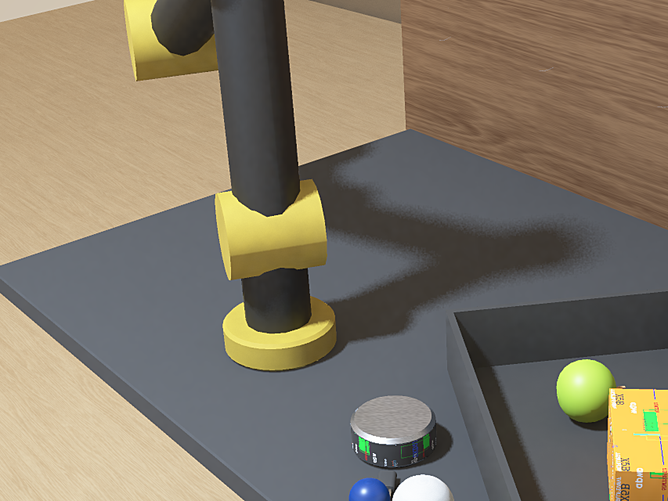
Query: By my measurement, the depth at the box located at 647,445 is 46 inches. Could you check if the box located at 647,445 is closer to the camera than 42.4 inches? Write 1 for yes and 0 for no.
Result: 0
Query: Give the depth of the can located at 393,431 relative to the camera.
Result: About 51.1 inches.
